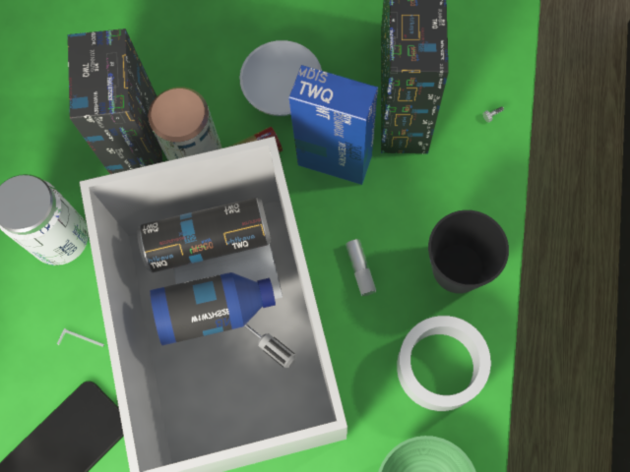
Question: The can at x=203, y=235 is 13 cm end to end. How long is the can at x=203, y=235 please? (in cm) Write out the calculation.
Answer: Physical span = 13.0 cm (your figure)
No estimate is needed, so the answer is 13.0 cm.
